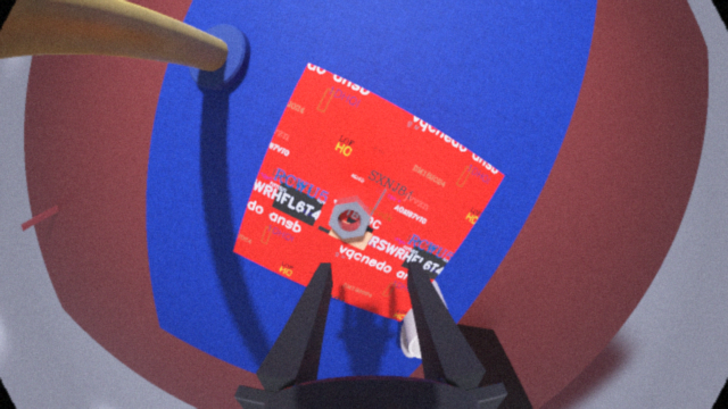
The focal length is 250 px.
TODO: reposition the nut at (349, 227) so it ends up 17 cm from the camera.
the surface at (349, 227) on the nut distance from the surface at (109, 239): 248.5 cm
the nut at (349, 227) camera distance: 22.4 cm
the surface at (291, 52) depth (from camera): 26.1 cm
